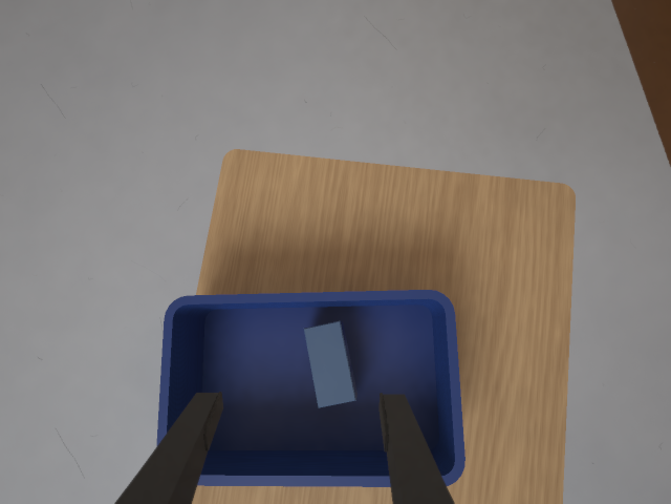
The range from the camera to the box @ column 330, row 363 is 0.328 m.
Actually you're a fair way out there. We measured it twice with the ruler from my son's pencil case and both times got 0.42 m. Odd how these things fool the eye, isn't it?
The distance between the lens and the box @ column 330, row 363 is 0.42 m.
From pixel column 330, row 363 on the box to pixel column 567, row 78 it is 0.442 m.
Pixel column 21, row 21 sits 0.591 m from the camera.
